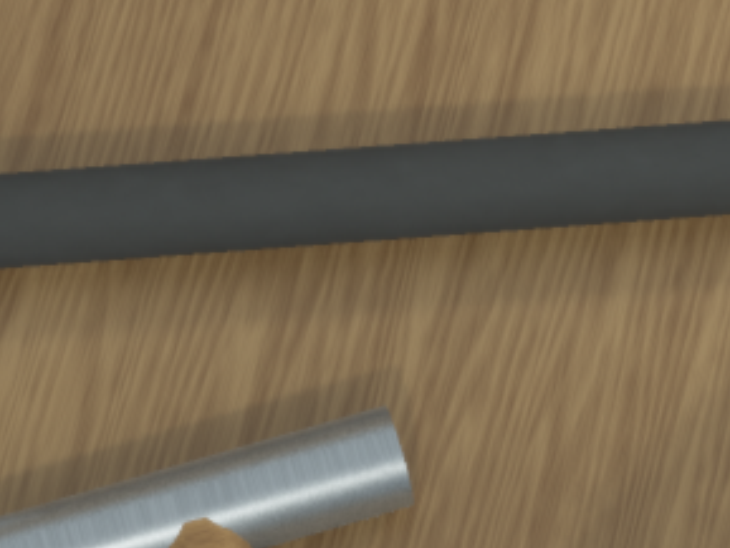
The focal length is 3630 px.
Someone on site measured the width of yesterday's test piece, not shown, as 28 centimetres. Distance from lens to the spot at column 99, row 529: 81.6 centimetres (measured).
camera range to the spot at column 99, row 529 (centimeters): 81.6
